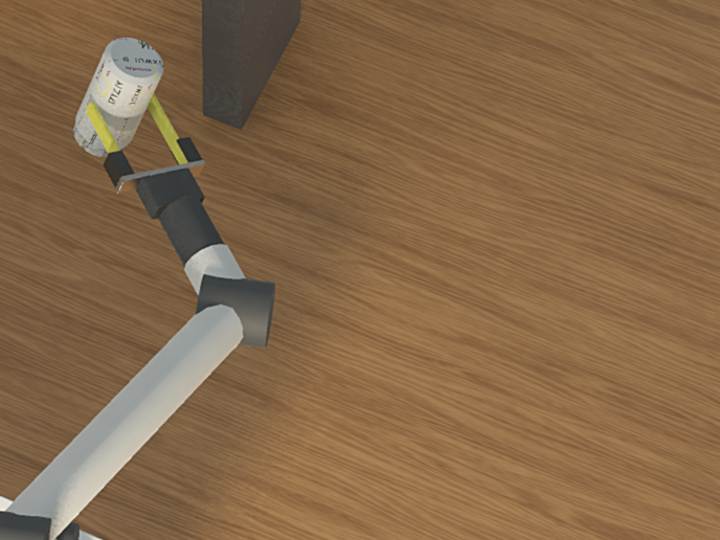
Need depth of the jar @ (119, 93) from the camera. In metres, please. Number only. 2.94
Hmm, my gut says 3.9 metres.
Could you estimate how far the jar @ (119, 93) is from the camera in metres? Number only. 2.94
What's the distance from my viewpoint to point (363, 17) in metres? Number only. 4.11
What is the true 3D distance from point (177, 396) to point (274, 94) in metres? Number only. 1.34
